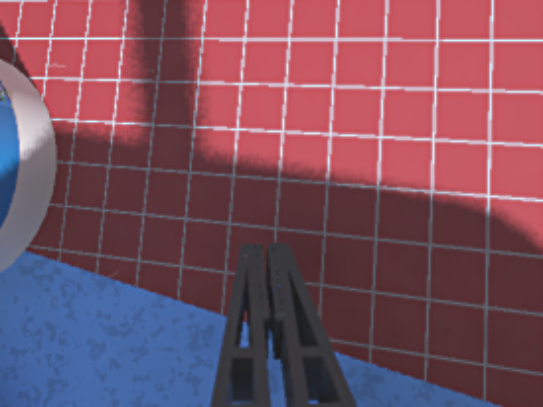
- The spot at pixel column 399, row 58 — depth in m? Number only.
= 0.13
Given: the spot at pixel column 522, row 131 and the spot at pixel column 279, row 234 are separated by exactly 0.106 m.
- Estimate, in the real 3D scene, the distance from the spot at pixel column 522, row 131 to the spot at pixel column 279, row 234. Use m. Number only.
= 0.106
